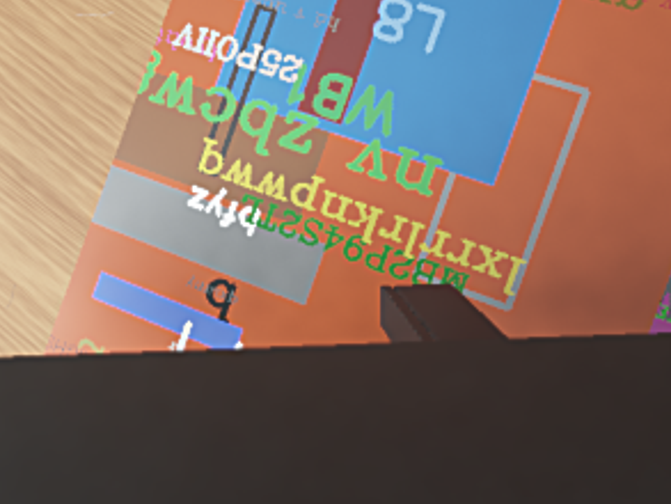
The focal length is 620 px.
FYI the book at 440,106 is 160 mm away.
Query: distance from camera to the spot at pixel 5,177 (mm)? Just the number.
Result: 177
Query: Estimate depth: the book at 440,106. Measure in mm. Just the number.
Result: 160
